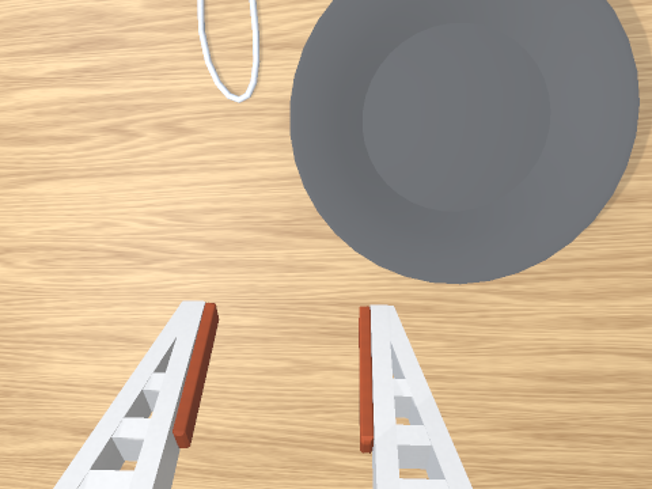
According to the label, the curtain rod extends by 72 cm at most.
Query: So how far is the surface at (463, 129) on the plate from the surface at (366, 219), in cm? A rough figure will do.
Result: It's about 8 cm.
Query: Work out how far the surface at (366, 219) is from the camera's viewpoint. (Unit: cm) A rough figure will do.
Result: Around 33 cm.
